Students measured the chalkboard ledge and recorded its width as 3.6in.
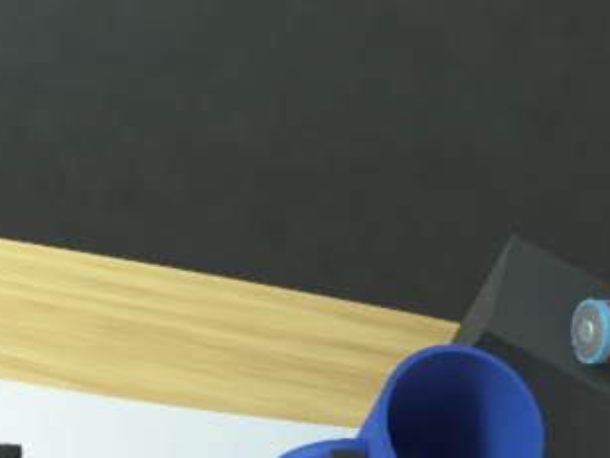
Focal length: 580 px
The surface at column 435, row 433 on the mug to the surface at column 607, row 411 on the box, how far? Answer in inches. Roughly 3.3in
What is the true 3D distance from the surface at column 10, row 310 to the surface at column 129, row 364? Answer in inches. Roughly 3.4in
